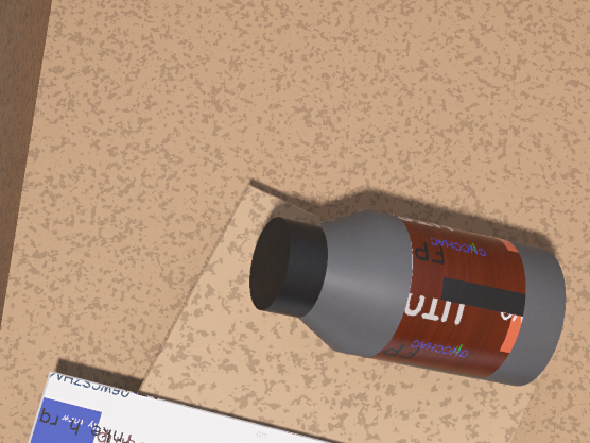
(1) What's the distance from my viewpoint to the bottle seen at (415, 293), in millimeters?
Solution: 620 millimetres
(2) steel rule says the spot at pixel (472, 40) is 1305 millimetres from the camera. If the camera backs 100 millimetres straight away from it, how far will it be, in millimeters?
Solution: 1405 millimetres
